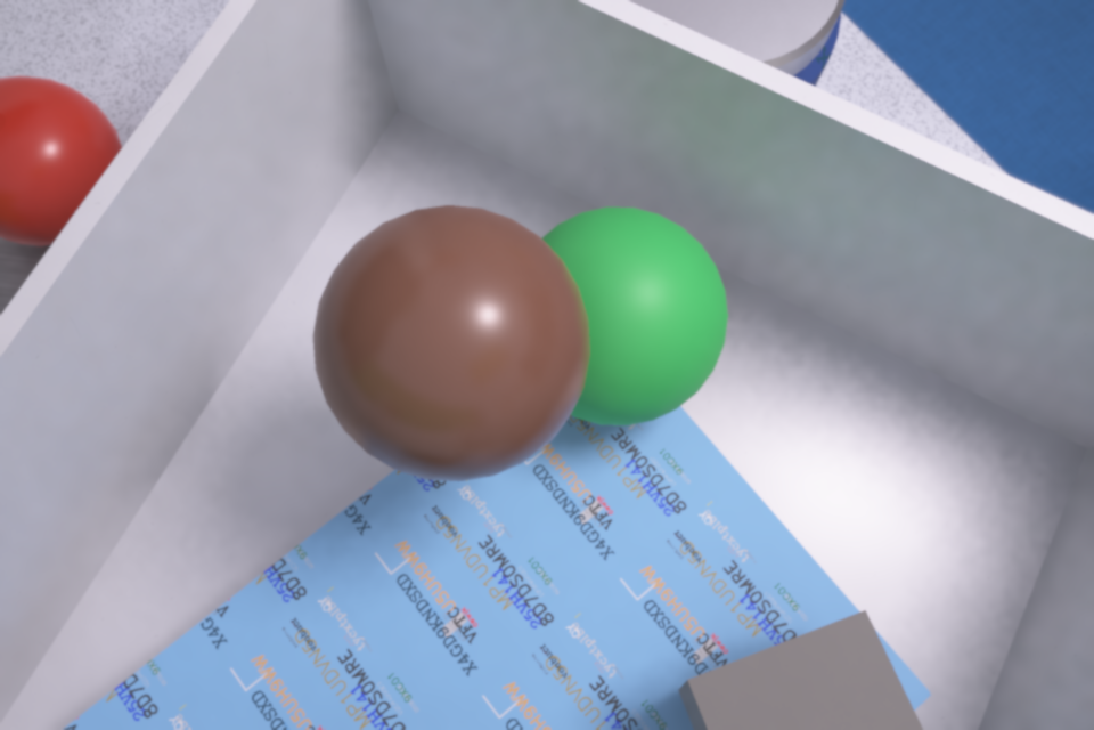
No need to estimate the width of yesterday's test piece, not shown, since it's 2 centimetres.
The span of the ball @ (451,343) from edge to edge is 7 centimetres.
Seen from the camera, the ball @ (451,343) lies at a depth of 21 centimetres.
